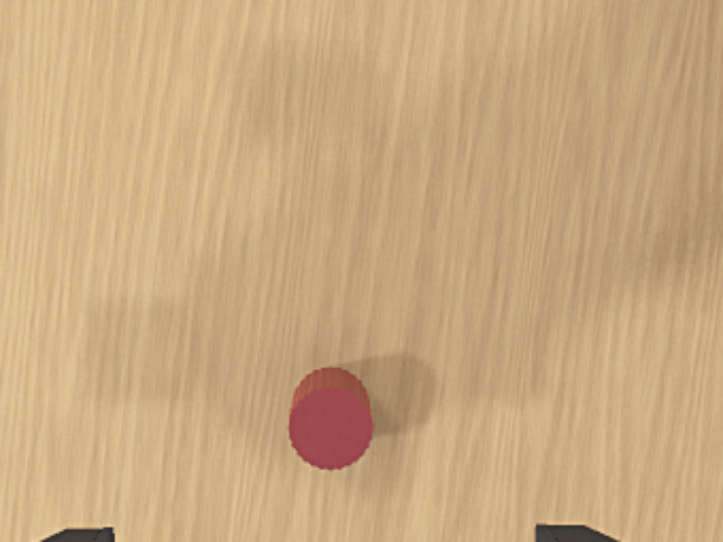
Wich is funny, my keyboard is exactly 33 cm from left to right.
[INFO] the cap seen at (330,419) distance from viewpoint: 28.2 cm.
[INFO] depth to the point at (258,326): 30.5 cm.
